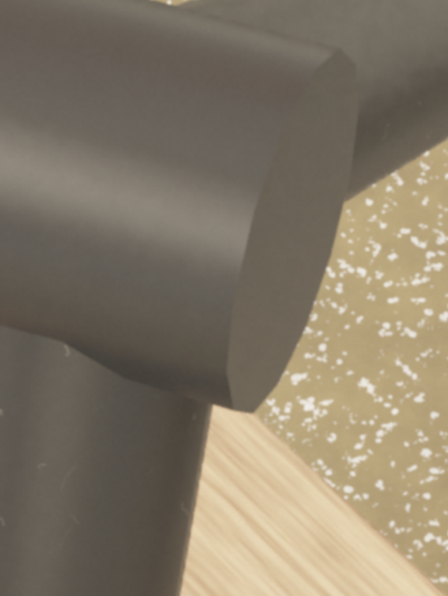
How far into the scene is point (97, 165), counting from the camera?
approx. 31.7 cm
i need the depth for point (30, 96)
approx. 32.2 cm
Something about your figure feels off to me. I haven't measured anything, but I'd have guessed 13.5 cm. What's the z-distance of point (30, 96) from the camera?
approx. 32.2 cm
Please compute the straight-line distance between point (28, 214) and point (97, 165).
approx. 1.3 cm
